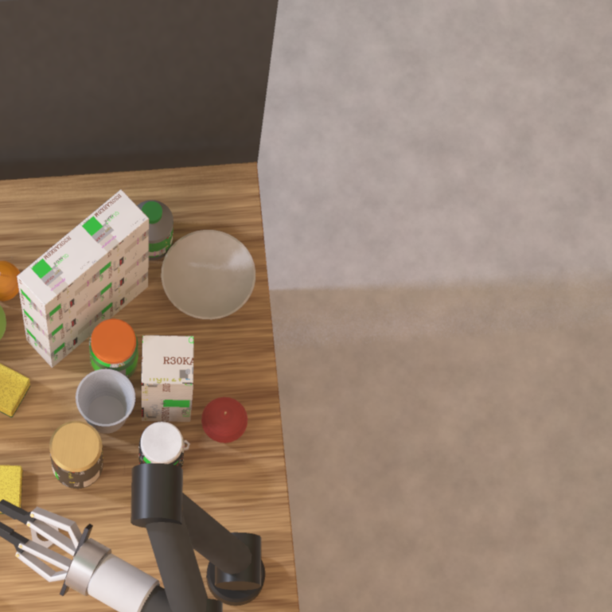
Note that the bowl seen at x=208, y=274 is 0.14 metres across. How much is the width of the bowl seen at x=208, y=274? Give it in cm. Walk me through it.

True size = 14.0 cm (as stated)
There's nothing to calculate: the width is 14.0 cm.
